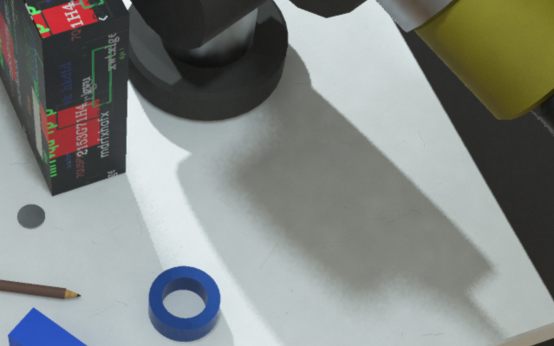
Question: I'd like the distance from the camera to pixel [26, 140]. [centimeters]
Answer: Roughly 100 cm

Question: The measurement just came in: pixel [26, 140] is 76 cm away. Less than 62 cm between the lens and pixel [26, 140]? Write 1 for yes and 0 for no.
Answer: 0

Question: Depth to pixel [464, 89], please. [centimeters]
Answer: Roughly 94 cm

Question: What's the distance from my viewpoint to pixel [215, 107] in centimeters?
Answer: Roughly 77 cm

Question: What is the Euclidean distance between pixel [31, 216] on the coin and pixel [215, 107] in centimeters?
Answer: Roughly 12 cm

